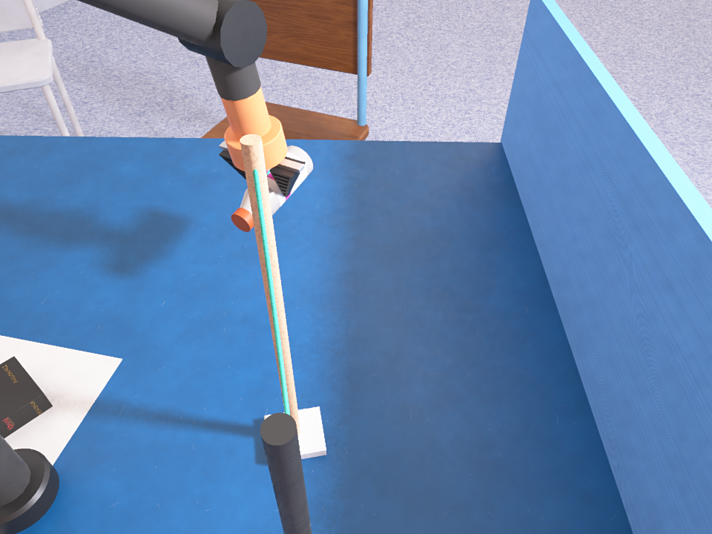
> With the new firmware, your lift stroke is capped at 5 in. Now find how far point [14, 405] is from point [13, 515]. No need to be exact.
6 in
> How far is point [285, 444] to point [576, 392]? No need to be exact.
23 in
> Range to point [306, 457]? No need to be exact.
24 in
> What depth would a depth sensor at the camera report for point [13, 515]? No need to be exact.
21 in
